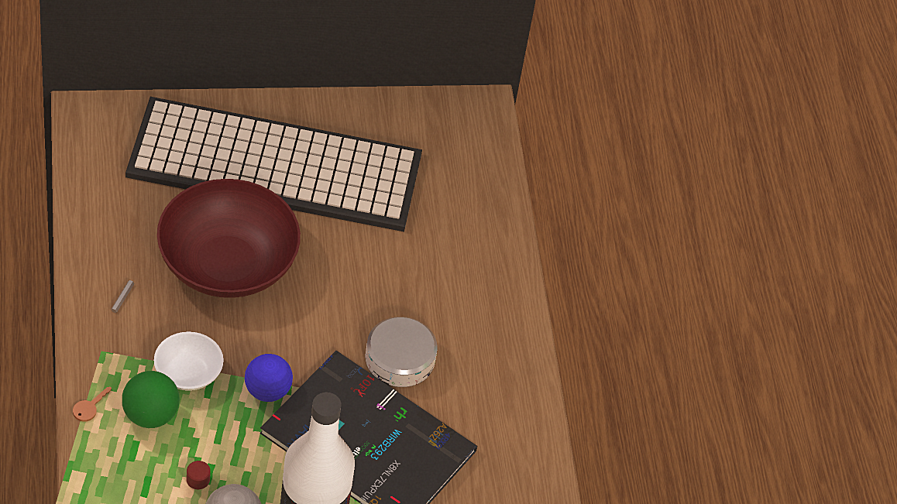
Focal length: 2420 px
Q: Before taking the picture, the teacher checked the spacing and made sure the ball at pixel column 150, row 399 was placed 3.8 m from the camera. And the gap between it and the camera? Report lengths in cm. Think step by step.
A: Depth = 380.0 cm (your figure)
There's nothing to calculate: the depth is 380.0 cm.
